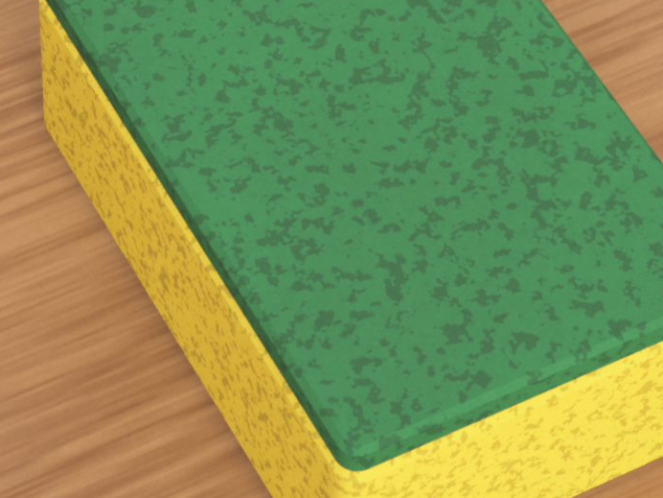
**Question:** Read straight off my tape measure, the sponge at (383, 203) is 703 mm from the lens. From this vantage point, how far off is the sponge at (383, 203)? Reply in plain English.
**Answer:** The depth is 703 mm.

